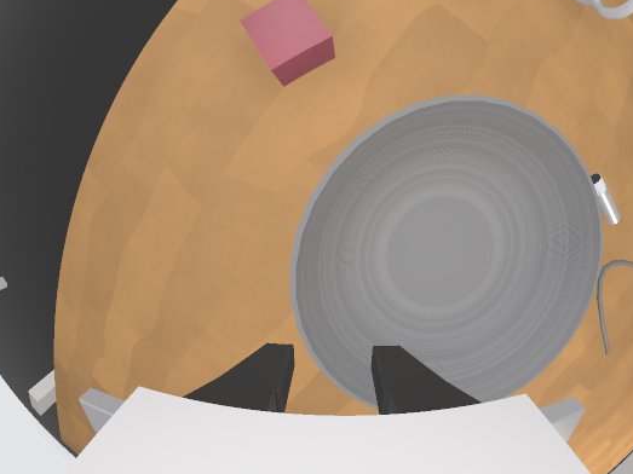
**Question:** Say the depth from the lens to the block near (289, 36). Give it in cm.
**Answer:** approximately 13.8 centimeters

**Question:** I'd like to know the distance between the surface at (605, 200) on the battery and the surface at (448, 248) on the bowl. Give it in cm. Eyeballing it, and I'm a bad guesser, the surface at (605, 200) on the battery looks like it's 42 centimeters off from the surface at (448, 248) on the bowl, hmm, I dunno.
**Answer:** approximately 15.5 centimeters

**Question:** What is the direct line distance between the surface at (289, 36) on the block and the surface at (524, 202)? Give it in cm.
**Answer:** approximately 18.2 centimeters

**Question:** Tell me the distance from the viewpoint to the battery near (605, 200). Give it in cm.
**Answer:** approximately 15.4 centimeters

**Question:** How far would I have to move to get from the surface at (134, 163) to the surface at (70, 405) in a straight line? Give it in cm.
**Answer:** approximately 45.9 centimeters

